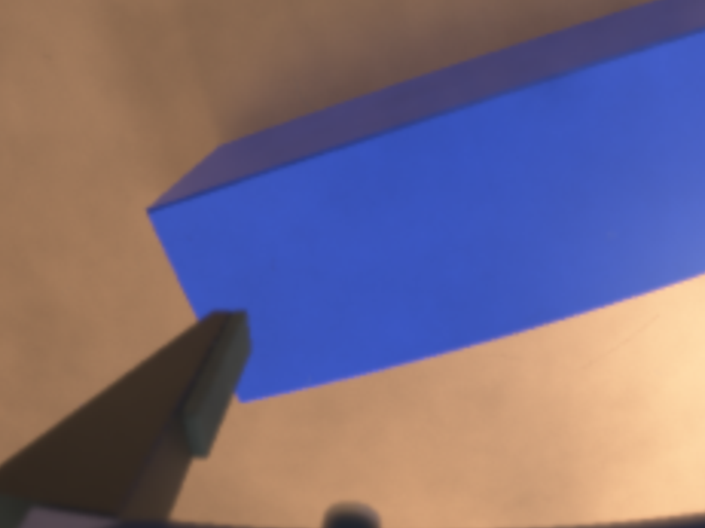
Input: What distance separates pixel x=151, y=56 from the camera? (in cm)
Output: 21 centimetres
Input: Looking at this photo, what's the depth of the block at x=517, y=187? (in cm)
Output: 15.1 centimetres
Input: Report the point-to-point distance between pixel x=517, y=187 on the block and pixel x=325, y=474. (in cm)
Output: 15.5 centimetres
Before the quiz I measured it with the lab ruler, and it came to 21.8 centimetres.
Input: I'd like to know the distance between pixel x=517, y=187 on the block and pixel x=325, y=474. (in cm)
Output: 21.8 centimetres
